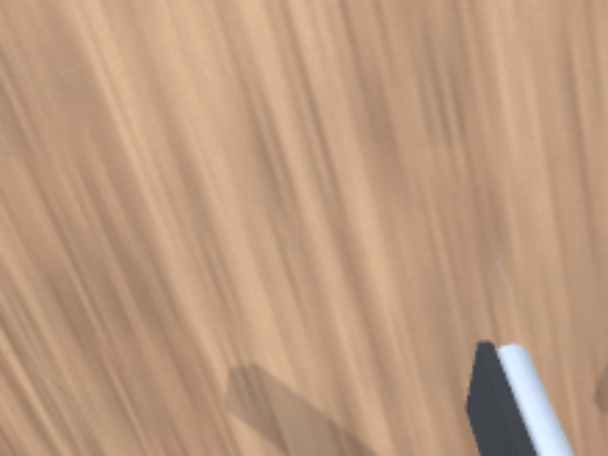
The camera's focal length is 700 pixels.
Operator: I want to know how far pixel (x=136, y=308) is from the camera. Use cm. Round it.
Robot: 14 cm
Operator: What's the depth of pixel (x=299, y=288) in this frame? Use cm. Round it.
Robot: 14 cm
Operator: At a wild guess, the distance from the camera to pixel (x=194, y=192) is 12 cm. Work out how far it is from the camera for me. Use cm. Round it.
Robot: 13 cm
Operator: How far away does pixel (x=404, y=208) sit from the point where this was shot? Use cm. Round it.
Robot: 13 cm
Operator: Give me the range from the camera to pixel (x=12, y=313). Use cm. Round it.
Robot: 14 cm
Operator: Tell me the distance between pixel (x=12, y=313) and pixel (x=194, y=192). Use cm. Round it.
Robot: 5 cm
